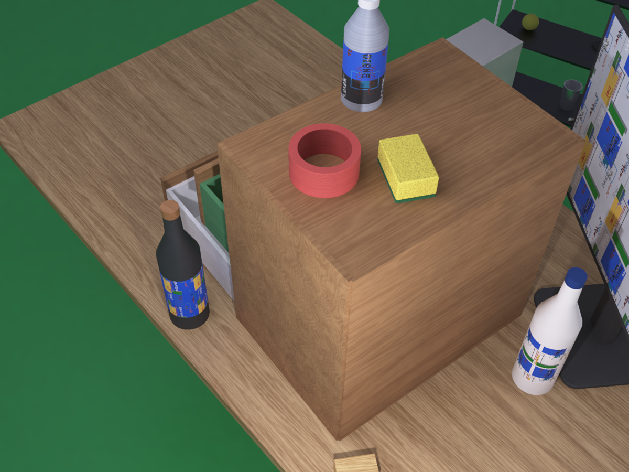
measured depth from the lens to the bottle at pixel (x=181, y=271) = 53.2 inches
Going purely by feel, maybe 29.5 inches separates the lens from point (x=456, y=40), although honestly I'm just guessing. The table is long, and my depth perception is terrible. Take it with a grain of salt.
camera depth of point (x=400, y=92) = 49 inches
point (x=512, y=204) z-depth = 45.5 inches
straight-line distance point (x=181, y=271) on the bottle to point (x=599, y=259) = 29.1 inches
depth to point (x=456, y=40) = 108.6 inches
